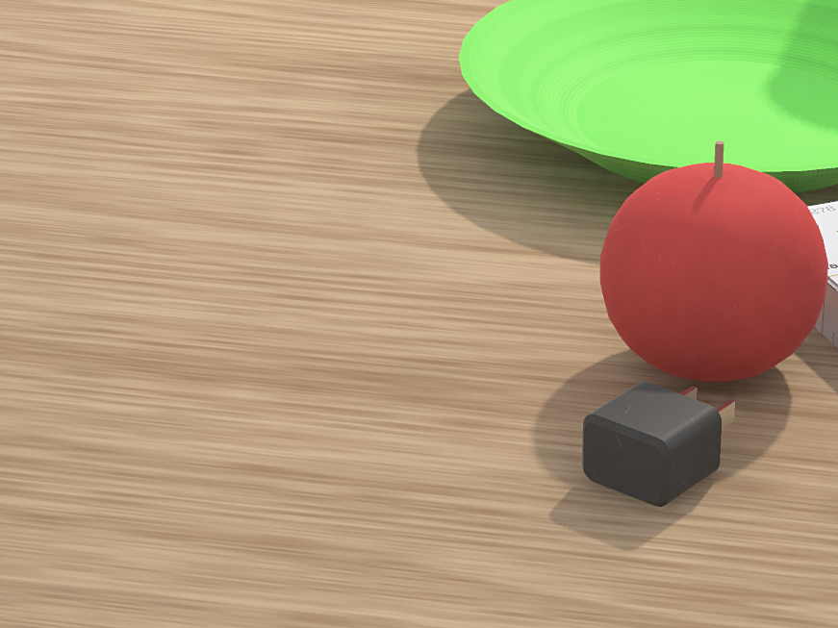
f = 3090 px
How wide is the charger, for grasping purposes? Around 3.9 cm.
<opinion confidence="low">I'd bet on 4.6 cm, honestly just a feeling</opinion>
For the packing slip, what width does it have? Around 3.9 cm.
